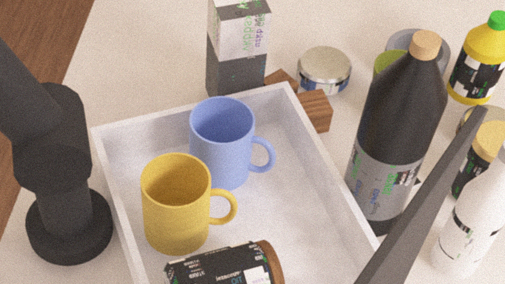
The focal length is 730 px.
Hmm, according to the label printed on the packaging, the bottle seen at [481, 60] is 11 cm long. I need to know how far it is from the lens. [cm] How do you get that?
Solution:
Physical size = 11.0 cm (as stated)
Endpoints: (461, 103), (504, 11)
Apparent size = √((504 - 461)² + (103 - 11)²) = 102 px
Distance from the camera = focal length × physical size / apparent size = 730 × 11.0 / 102 = 78.7 cm
